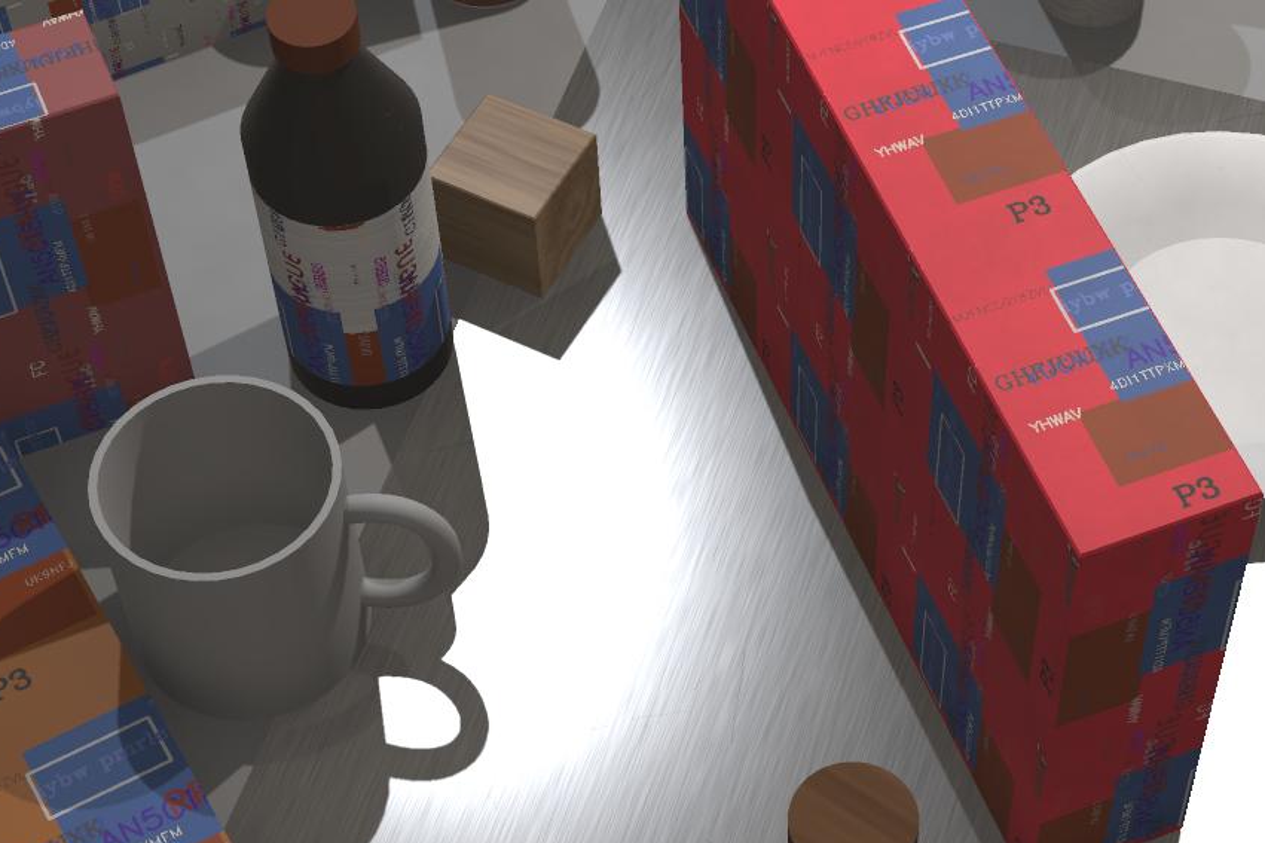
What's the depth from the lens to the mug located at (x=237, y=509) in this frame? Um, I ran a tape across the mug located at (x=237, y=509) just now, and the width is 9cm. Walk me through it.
Actual size = 9.0 cm (as stated)
Edges: (132, 407), (354, 663)
Size in the image = sqrt((354 - 132)**2 + (663 - 407)**2) = 339 px
Focal length ~ 2950 px
Distance from the camera = focal length * actual size / size in the image = 2950 * 9.0 / 339 = 78.3 cm
